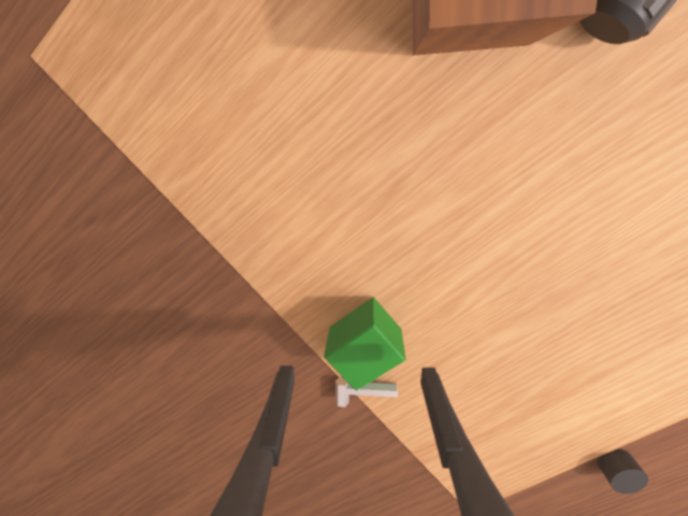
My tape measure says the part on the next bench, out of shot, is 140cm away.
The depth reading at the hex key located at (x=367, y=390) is 19.9cm.
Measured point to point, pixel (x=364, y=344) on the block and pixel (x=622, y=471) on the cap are 17cm apart.
